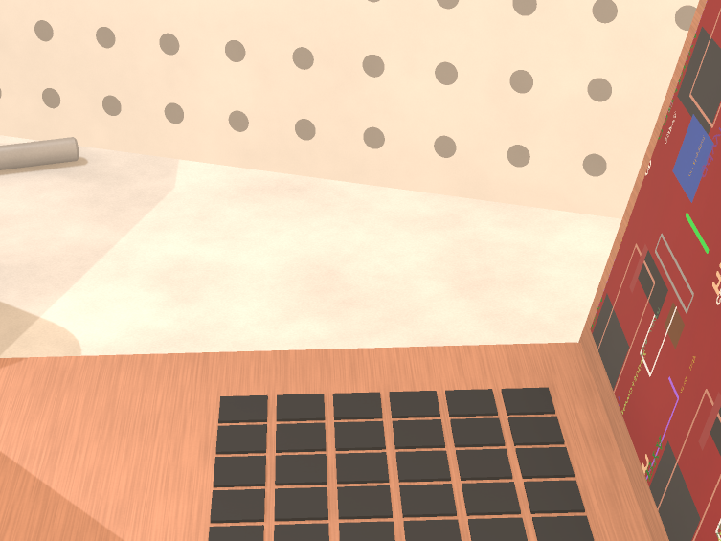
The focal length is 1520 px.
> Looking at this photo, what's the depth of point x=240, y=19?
Roughly 101.2 cm
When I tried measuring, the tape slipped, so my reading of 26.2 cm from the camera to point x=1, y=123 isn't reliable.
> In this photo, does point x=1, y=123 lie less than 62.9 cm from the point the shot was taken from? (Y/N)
N
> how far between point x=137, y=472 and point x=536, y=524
Roughly 12.5 cm
